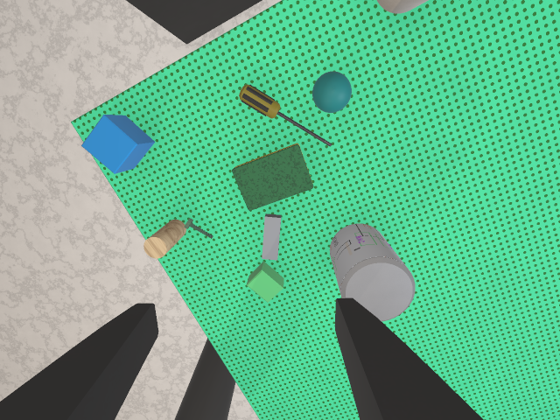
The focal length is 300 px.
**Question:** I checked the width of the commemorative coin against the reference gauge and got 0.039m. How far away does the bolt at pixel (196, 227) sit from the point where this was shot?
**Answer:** 0.397m

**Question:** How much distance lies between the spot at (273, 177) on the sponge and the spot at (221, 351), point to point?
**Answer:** 0.29m

